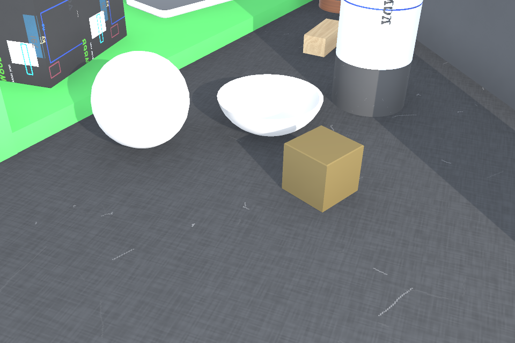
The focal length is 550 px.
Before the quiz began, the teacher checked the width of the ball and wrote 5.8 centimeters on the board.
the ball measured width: 5.8 centimeters
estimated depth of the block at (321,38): 48.3 centimeters
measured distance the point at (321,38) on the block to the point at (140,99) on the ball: 22 centimeters
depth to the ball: 31.7 centimeters
